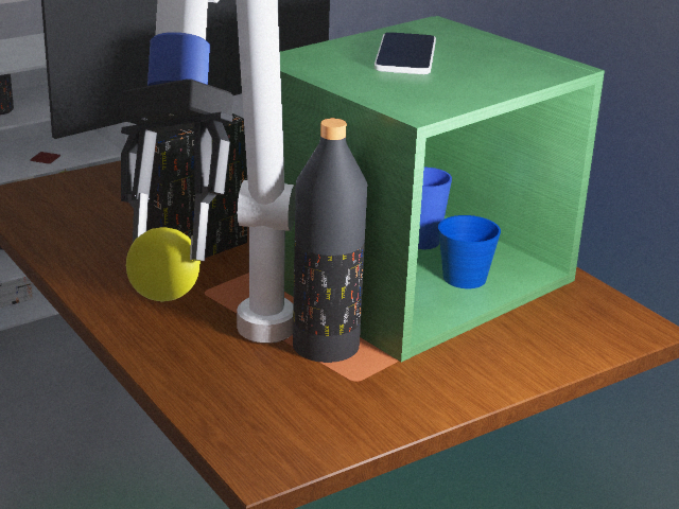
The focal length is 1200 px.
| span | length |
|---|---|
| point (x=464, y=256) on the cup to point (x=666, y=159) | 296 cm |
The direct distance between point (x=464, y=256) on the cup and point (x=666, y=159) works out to 296 cm.
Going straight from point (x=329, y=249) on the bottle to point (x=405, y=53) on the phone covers 33 cm.
